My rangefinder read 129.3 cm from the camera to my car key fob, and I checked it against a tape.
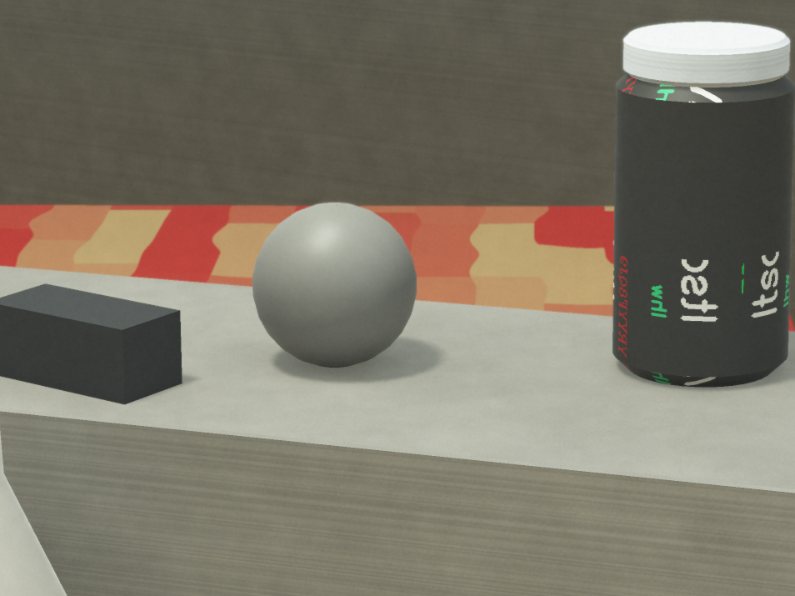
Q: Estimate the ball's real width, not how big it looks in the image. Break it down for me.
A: Distance ≈ 114.0 cm
Opposite edges: (252, 285), (416, 285)
Apparent size = 416 − 252 = 164 px
Focal length ≈ 2840 px
Physical size = distance × apparent size / focal length = 114.0 × 164 / 2840 = 6.6 cm
